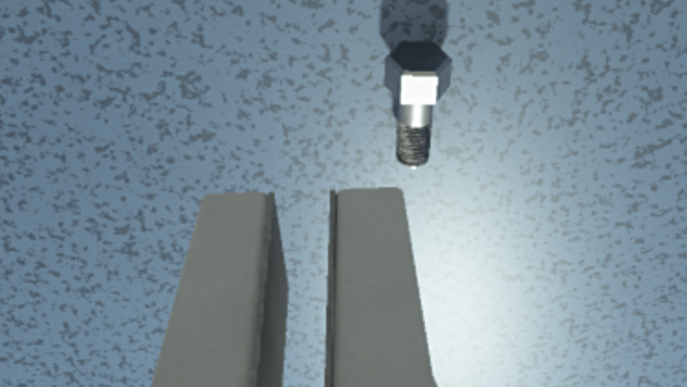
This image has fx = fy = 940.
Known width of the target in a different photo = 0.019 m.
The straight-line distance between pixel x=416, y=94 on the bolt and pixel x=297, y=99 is 0.031 m.
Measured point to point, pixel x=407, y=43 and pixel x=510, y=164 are 0.045 m apart.
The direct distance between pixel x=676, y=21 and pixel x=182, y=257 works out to 0.138 m.
